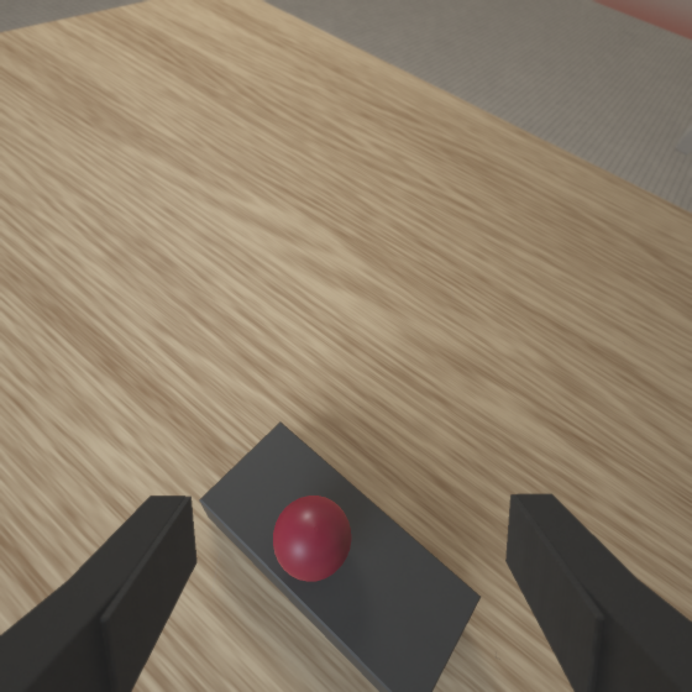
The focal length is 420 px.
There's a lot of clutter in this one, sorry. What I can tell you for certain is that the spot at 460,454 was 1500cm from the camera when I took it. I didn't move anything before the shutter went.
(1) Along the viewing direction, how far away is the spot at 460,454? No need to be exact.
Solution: Roughly 24cm. The 1500cm figure must have the wrong number or unit.
